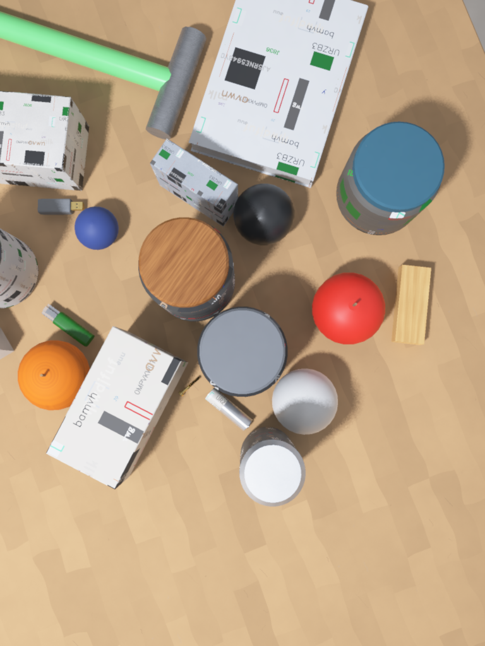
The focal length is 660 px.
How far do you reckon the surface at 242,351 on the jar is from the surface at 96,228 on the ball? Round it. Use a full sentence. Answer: In the real scene, the surface at 242,351 on the jar and the surface at 96,228 on the ball are separated by 8 inches, point to point.
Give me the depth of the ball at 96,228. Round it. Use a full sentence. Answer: The ball at 96,228 has a depth from the camera of 25 inches.
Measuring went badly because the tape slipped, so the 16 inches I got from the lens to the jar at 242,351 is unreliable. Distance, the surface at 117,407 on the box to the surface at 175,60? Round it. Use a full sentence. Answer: The vector from the surface at 117,407 on the box to the surface at 175,60 has a length of 14 inches.
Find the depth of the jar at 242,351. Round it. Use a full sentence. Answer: The camera sees the jar at 242,351 at a depth of 23 inches.
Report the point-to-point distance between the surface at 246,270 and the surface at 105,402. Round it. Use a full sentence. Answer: The straight-line distance between the surface at 246,270 and the surface at 105,402 is 8 inches.
